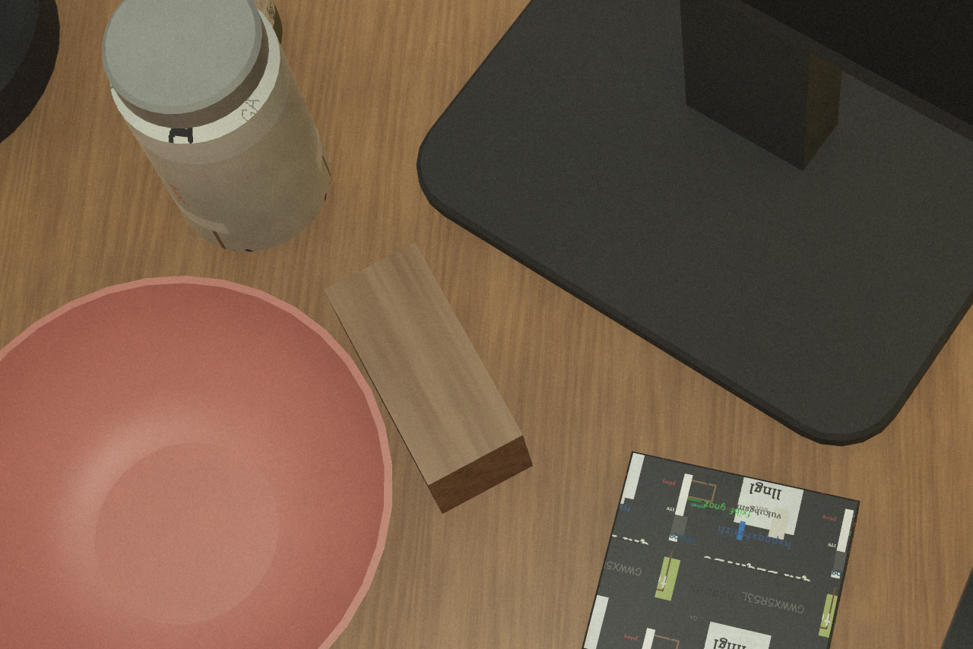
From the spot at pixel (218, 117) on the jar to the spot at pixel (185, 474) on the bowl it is 14.8 centimeters.
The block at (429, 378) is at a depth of 74.5 centimeters.
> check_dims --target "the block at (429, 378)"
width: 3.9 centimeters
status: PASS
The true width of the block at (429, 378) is 3.9 centimeters.
